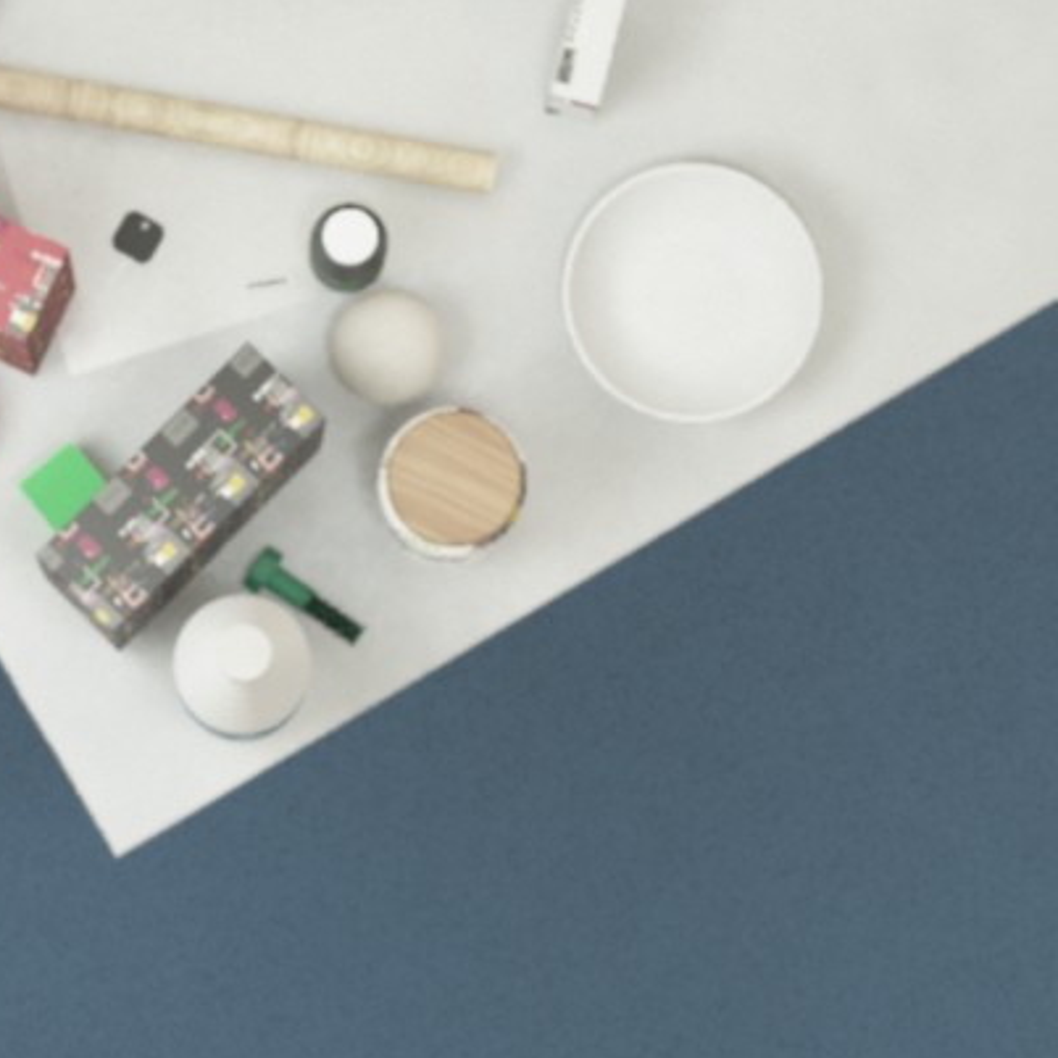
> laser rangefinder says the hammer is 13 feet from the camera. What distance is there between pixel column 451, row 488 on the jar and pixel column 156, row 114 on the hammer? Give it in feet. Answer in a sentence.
It comes to 1 foot.
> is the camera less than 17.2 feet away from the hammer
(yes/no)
yes
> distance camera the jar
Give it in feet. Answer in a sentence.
That's 12.6 feet.
